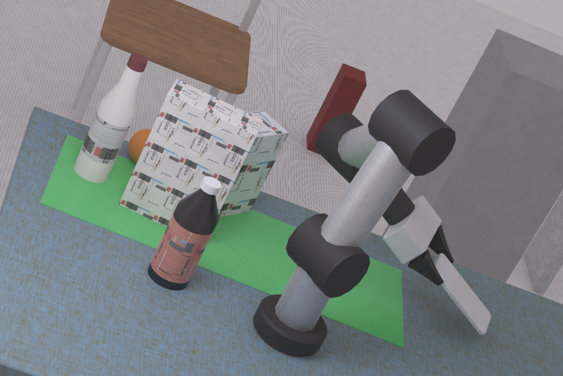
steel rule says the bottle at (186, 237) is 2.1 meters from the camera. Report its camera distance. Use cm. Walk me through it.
Depth ≈ 210.0 cm (given)
So the depth is 210.0 cm.
